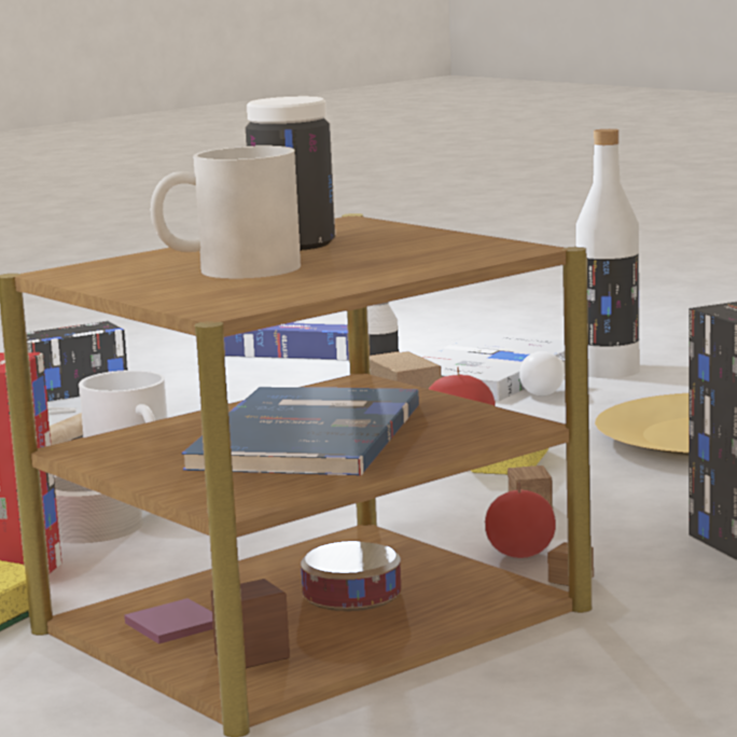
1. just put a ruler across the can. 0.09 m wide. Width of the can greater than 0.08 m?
yes
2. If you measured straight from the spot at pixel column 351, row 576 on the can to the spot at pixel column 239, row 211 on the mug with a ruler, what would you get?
0.36 m
